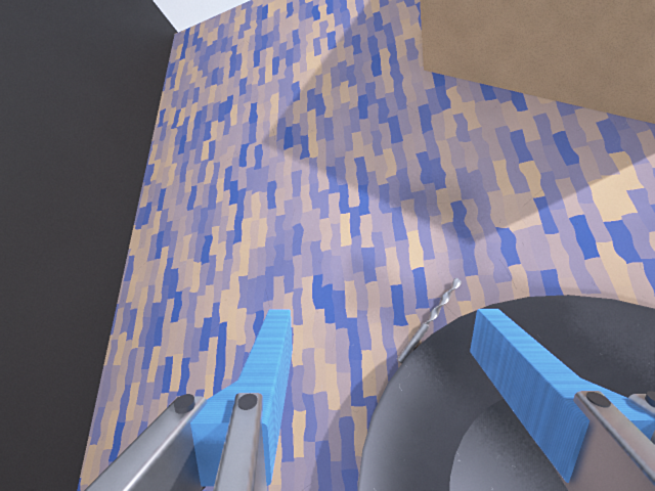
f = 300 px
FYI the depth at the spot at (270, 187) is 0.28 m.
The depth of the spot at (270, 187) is 0.28 m.
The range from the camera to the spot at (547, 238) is 0.191 m.
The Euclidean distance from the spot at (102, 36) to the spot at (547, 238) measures 0.457 m.
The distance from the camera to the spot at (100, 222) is 0.291 m.
